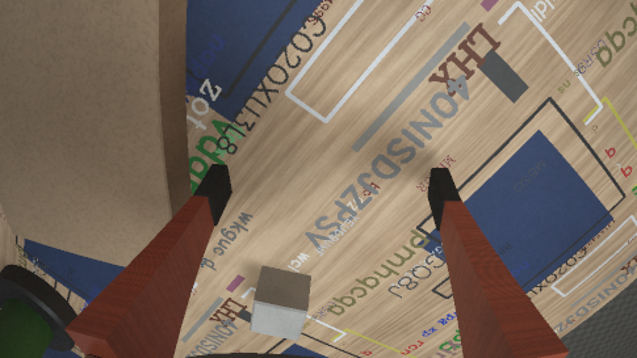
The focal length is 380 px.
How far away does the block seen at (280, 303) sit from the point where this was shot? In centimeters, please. approx. 18.4 centimetres
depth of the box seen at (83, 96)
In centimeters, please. approx. 13.1 centimetres
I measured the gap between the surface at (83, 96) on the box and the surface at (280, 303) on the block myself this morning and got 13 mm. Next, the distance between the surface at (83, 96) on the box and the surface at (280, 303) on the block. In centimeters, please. Roughly 13.2 centimetres. The 13 mm figure must have the wrong number or unit.
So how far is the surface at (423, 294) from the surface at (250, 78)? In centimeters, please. approx. 15.4 centimetres
